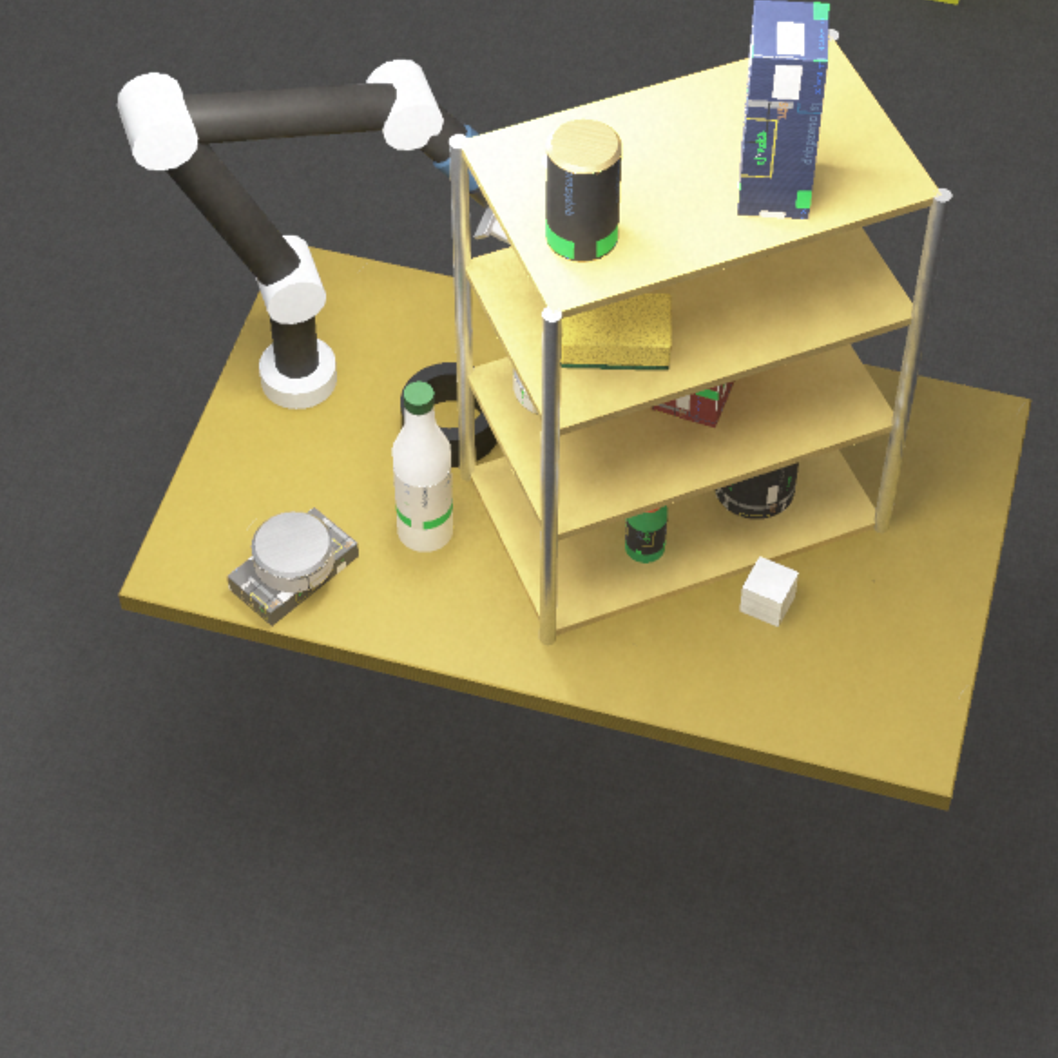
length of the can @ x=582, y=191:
13 cm.
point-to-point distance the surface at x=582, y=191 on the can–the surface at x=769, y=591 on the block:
60 cm.
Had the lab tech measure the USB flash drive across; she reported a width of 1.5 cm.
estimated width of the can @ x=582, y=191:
6 cm.
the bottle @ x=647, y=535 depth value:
264 cm.
